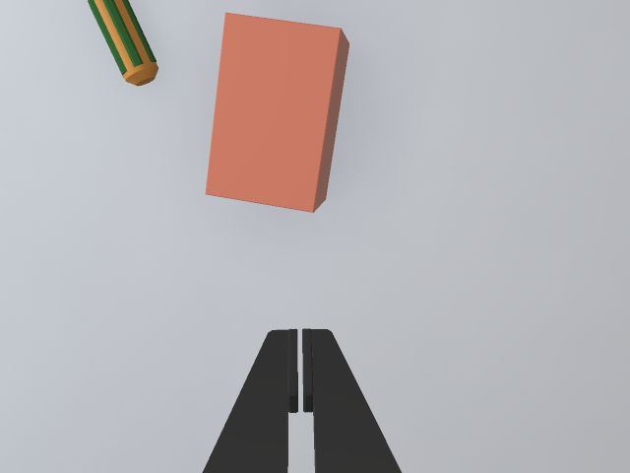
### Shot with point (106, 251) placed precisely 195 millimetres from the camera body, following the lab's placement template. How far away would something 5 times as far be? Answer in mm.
That comes to 975 millimetres.

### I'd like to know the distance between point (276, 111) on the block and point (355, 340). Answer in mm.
I get 80 millimetres.

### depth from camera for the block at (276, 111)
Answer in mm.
The depth is 150 millimetres.

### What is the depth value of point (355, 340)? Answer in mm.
189 millimetres from the camera.

